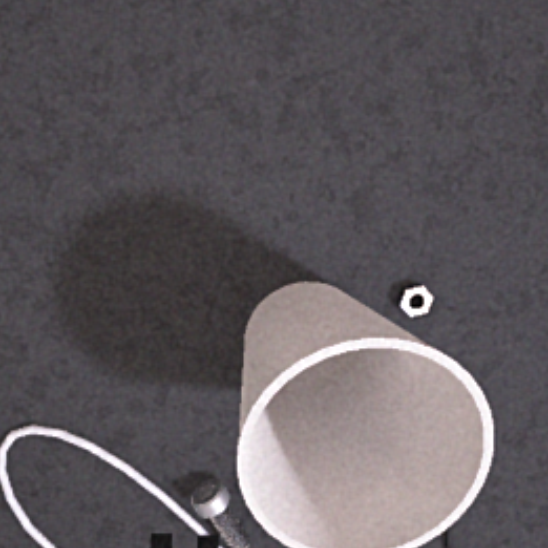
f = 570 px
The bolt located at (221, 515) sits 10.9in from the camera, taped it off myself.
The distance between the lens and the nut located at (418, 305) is 10.7in.
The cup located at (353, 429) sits 9.8in from the camera.
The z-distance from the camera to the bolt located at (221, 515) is 10.9in.
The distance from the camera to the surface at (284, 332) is 8in.
